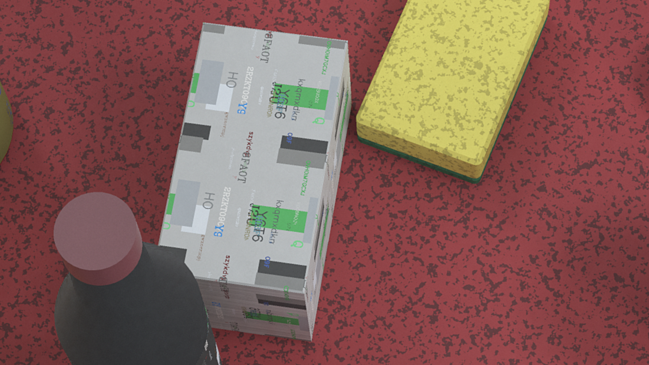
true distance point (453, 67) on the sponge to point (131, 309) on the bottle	26 cm
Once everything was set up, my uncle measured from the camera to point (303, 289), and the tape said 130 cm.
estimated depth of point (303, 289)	130 cm
